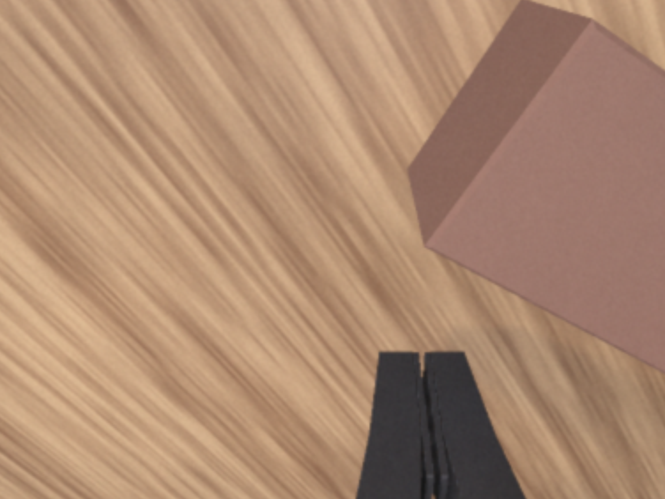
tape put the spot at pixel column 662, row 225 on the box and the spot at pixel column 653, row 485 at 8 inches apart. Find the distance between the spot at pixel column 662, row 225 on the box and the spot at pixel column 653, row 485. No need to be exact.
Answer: Based on your figure, 8 inches.
